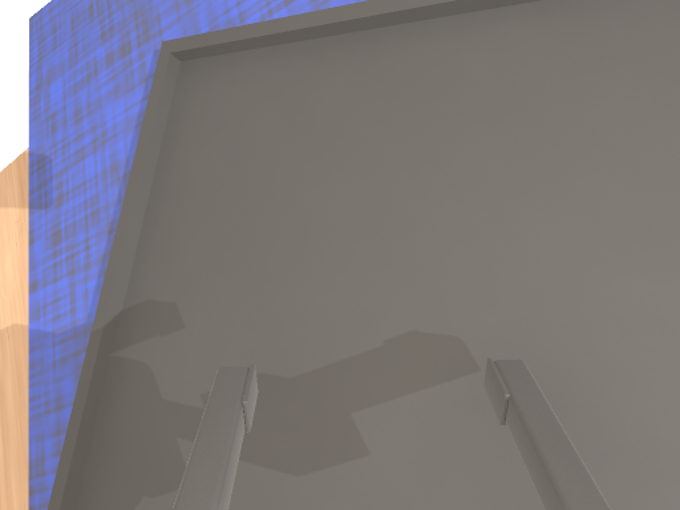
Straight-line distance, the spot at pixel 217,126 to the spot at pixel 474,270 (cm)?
Approximately 14 cm.
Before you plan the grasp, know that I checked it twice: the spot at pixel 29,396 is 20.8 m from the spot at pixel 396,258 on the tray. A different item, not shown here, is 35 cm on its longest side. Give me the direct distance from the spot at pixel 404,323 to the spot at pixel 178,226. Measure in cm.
Roughly 12 cm.
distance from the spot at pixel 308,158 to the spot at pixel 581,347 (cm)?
That's roughly 12.3 cm.
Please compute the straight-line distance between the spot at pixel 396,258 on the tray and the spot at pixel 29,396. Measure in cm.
About 20.8 cm, going by the photo. Is 20.8 m a typo?
